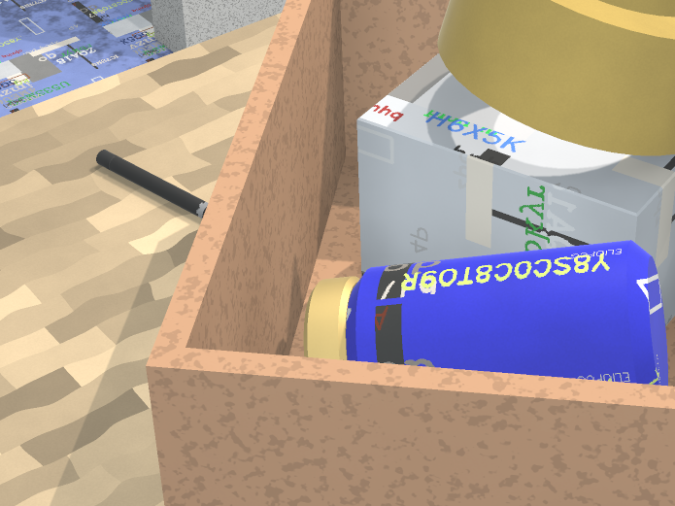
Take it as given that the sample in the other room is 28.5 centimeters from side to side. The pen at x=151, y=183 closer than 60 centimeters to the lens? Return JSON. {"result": false}
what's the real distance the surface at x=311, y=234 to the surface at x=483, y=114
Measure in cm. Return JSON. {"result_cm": 9.3}
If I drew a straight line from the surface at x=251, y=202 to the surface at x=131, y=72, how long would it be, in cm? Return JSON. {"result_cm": 30.2}
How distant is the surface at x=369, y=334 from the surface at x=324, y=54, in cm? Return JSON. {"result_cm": 18.5}
